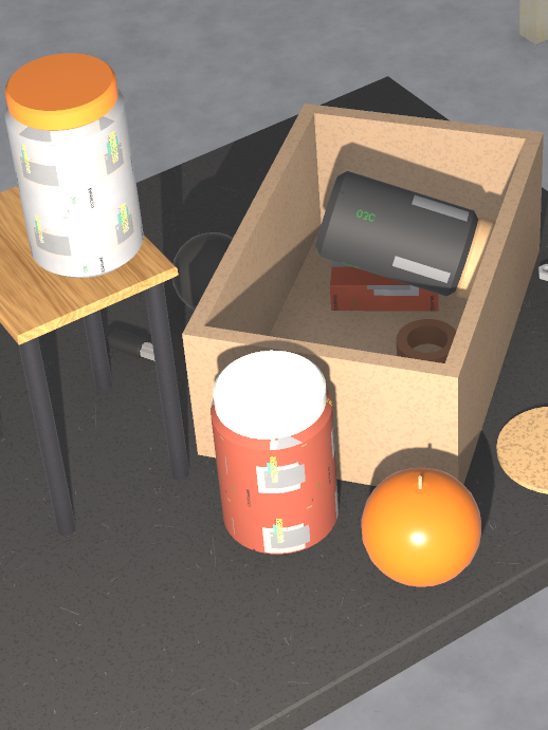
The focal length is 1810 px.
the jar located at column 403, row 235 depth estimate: 1392 millimeters.
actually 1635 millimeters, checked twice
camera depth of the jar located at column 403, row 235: 1635 millimeters.
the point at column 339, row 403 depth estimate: 1507 millimeters.
